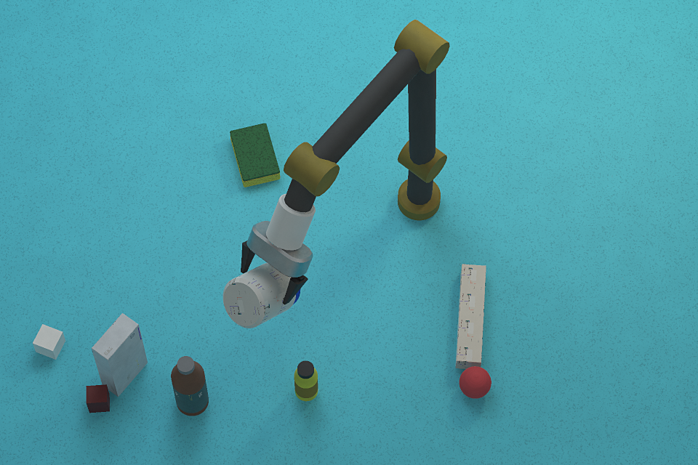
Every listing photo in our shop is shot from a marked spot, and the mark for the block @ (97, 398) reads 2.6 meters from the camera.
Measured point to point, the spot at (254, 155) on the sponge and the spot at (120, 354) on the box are 0.4 meters apart.
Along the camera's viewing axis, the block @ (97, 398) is 2.6 meters out.
